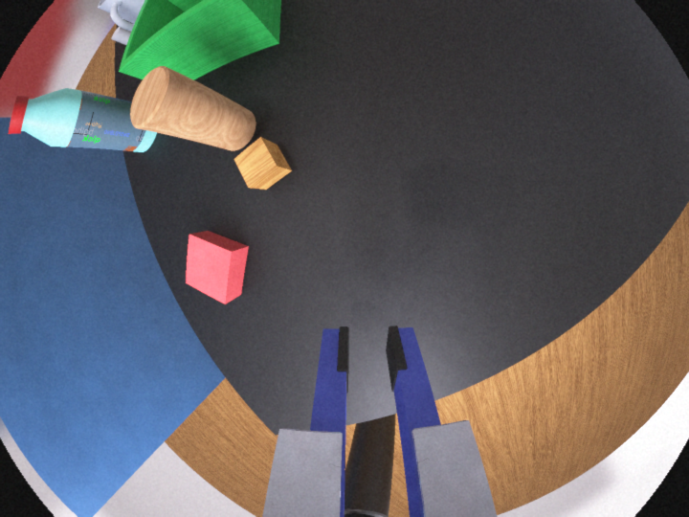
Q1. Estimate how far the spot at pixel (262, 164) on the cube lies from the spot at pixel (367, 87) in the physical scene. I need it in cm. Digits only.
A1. 8.8

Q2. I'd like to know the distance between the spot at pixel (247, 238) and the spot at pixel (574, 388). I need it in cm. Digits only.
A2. 217

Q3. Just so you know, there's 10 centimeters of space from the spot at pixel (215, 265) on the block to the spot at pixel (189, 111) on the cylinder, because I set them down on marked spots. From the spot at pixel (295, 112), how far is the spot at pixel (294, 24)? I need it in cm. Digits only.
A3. 8.6

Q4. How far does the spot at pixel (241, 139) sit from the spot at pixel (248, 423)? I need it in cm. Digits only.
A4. 203.8

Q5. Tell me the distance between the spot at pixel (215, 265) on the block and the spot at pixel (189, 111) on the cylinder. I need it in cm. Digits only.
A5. 10

